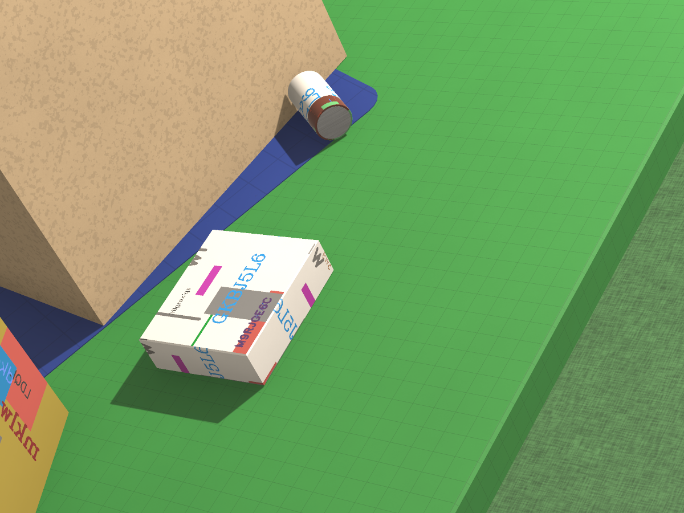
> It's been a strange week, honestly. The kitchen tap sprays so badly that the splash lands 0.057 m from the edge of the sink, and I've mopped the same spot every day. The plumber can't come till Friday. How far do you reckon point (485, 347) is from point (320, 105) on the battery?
approximately 0.239 m
